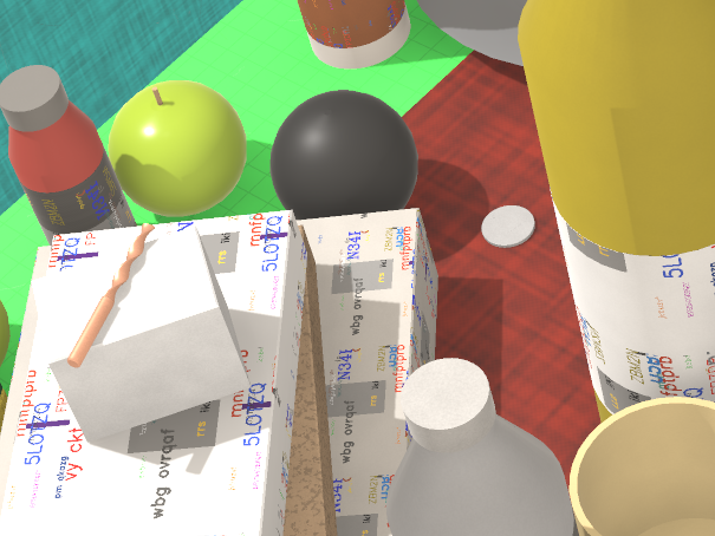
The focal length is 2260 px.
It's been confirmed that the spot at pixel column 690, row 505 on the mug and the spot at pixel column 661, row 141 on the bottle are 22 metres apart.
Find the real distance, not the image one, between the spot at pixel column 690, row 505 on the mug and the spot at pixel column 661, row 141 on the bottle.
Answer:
I think there's been a mix-up: it looks like 0.203 metres, not 22 metres.
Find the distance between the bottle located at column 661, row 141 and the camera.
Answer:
Around 0.781 metres.
